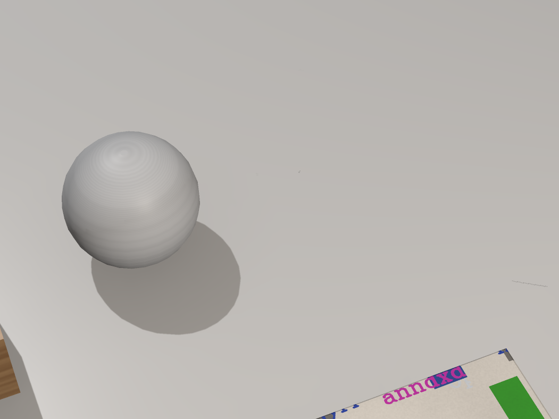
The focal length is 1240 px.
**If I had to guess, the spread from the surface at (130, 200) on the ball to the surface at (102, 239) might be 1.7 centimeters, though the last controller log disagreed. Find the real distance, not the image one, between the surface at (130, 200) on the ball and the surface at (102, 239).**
2 centimeters

